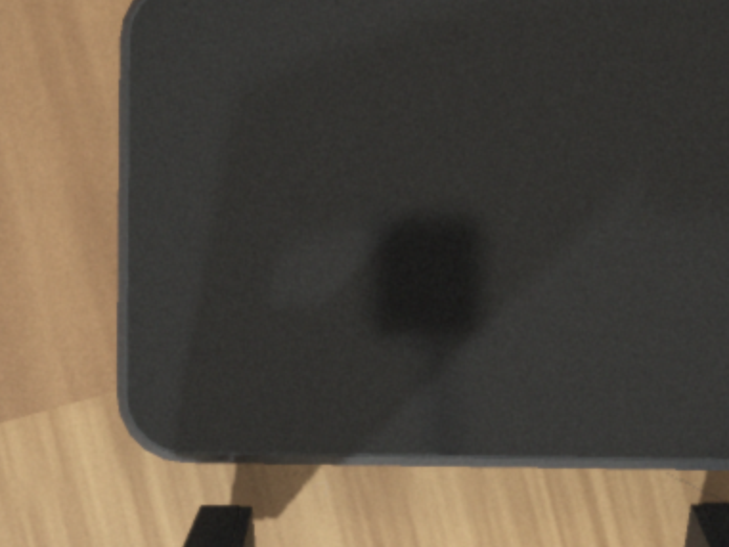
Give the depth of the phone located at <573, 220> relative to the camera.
13.4 cm.
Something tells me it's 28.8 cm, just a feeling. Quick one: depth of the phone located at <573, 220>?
13.4 cm.
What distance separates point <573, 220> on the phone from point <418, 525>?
5.1 cm.
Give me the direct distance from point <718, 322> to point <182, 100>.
8 cm.
